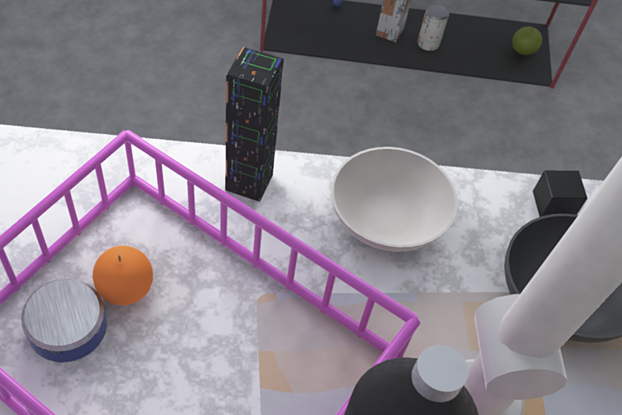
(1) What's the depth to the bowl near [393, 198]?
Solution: 0.902m
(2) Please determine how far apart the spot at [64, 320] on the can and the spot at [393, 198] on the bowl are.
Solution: 0.408m
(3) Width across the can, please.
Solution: 0.083m
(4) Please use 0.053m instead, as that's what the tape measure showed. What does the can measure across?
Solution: 0.053m
